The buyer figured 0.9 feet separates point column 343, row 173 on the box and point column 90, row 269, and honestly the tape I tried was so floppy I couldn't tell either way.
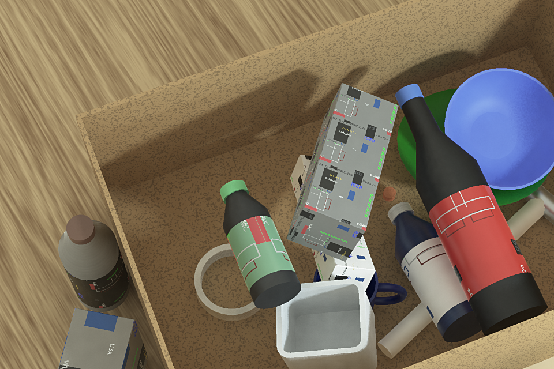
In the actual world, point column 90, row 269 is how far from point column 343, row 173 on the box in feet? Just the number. 1
